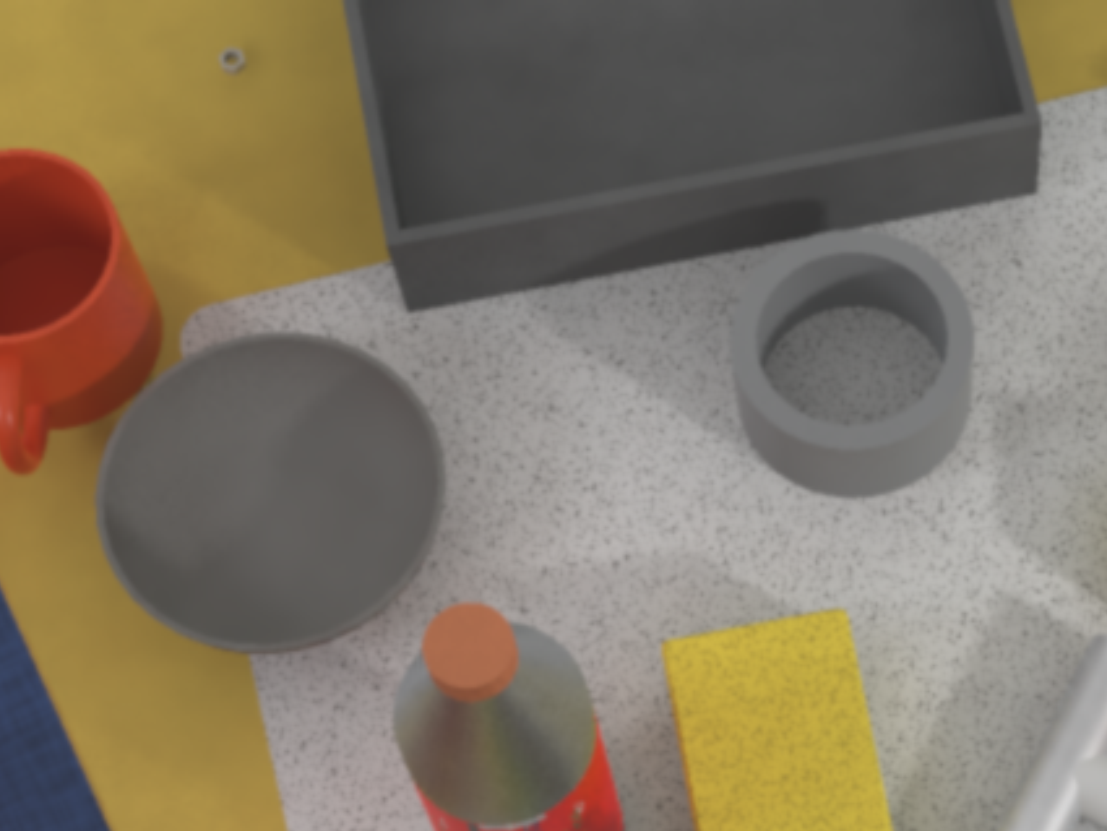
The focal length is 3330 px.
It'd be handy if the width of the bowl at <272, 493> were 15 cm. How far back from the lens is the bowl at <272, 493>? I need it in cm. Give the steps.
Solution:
Physical span ≈ 13.5 cm
Endpoints: (97, 492), (444, 492)
Span in pixels = 444 − 97 = 347 px
Depth = focal length × physical span / span in pixels = 3330 × 13.5 / 347 = 129.6 cm
